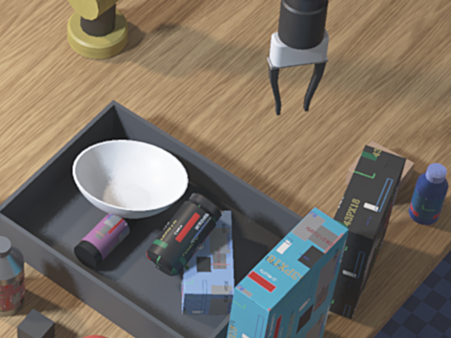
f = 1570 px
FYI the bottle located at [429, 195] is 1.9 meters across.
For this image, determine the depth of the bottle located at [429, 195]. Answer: Approx. 2.46 meters.
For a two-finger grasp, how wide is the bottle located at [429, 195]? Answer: It looks closer to 0.05 meters, so I'd double-check that 1.9 meters.
